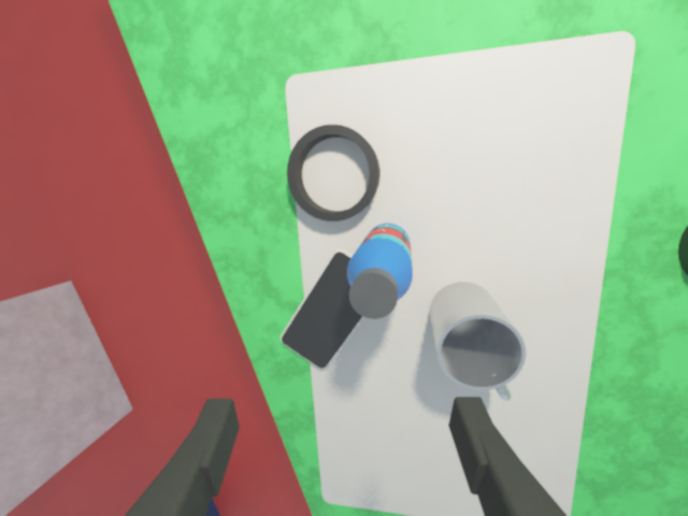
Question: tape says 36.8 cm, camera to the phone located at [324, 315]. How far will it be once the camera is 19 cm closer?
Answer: 17.8 cm.

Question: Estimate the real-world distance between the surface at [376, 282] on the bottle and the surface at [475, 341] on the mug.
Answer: Around 20.6 cm.

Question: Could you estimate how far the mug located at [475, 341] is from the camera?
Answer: Around 33.7 cm.

